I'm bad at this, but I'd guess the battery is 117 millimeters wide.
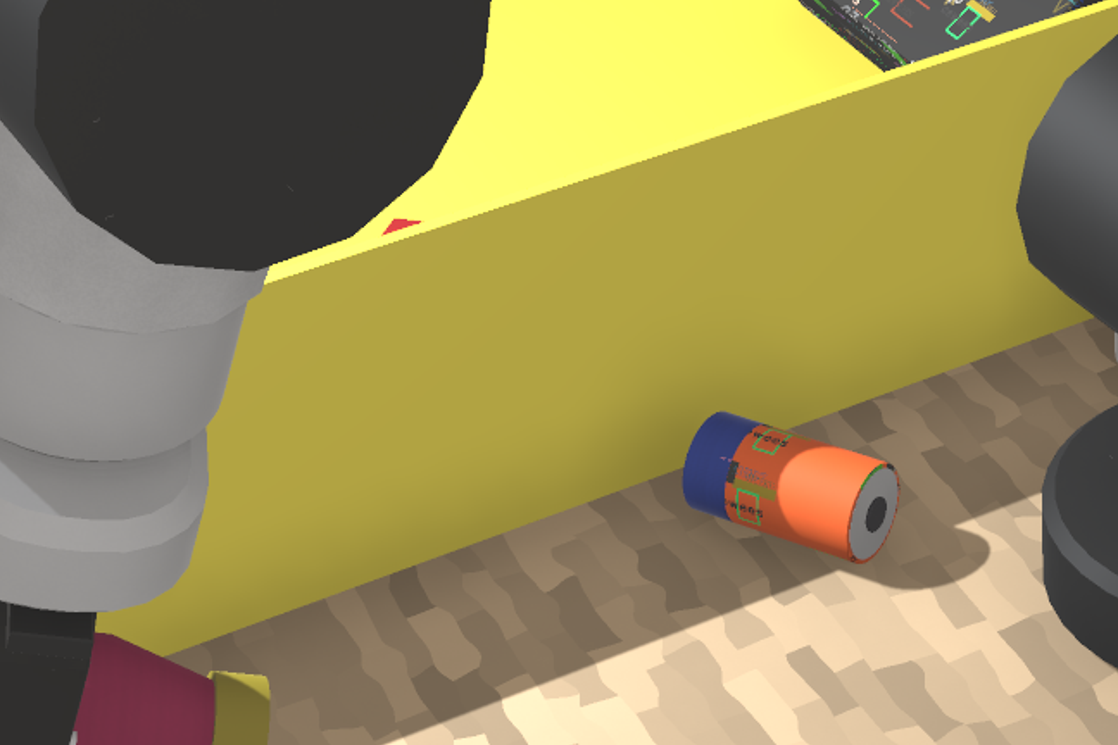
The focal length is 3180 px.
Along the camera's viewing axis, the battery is 988 millimeters out.
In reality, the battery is 32 millimeters wide.
